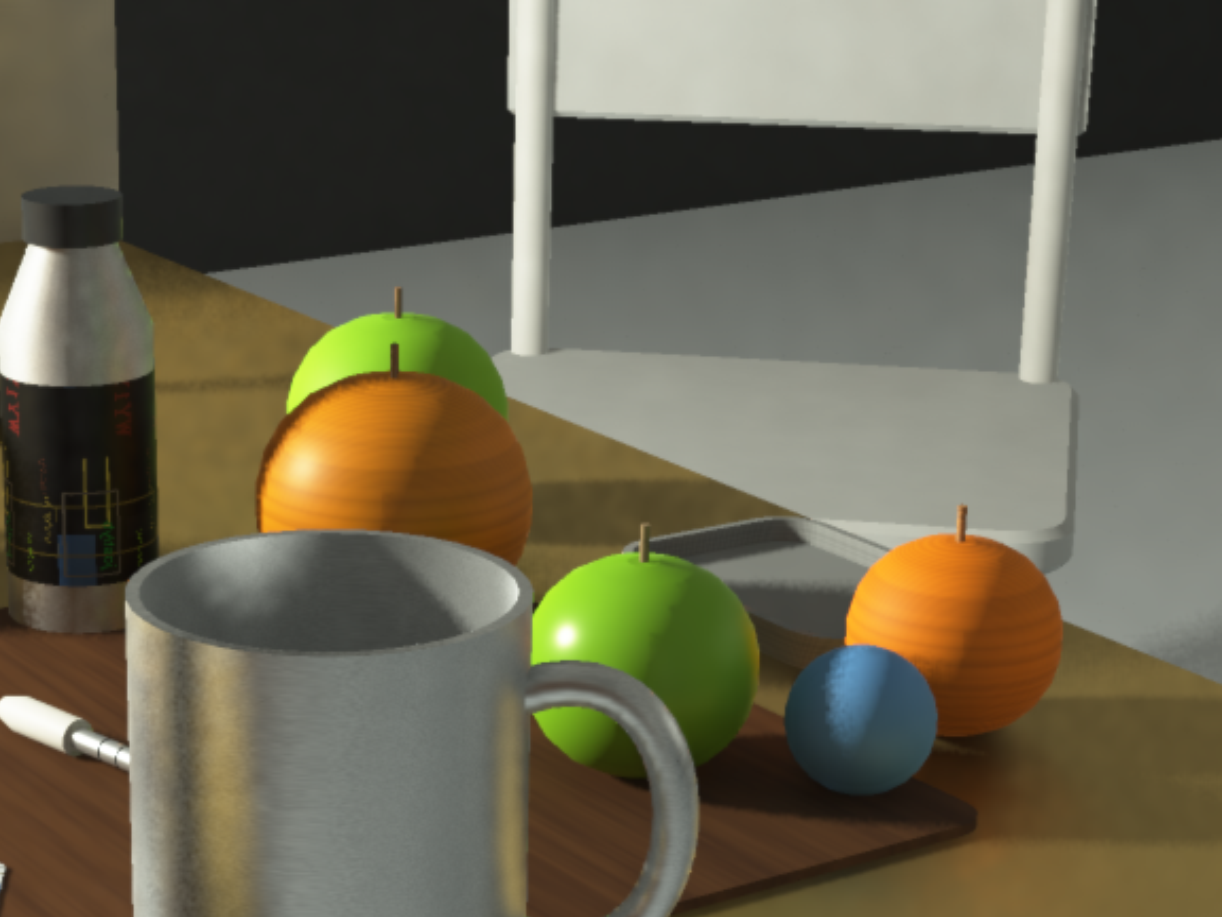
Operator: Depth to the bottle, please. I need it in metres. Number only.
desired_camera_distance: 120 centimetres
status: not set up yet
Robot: 0.921
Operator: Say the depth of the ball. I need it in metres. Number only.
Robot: 0.795
